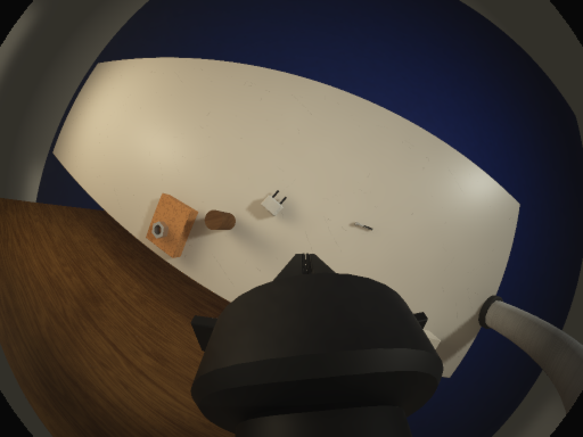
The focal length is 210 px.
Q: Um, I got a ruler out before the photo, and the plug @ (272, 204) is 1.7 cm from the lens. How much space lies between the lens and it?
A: It looks closer to 38.1 cm, so I'd double-check that 1.7 cm.
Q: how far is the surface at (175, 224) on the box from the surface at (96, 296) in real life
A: roughly 46.5 cm
